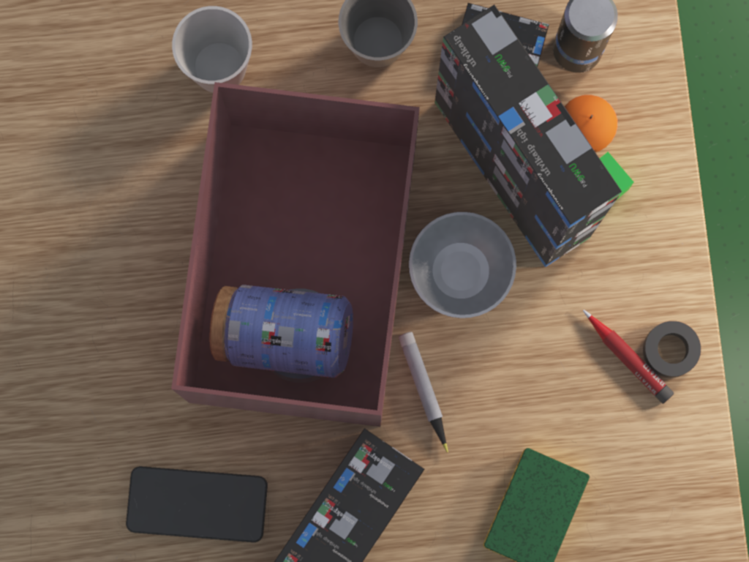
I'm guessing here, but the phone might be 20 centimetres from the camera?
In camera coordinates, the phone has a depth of 193 centimetres.
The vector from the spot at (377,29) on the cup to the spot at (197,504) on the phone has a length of 53 centimetres.
